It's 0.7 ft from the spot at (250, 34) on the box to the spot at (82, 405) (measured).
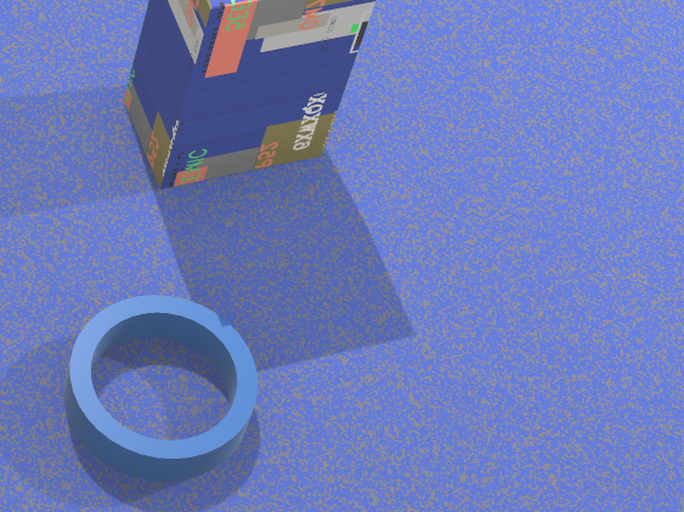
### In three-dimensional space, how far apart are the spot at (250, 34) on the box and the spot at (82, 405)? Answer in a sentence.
The stated value is 0.7 ft.

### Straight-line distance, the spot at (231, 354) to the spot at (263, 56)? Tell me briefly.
0.5 ft

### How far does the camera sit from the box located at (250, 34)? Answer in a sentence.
It's 5.6 ft away.

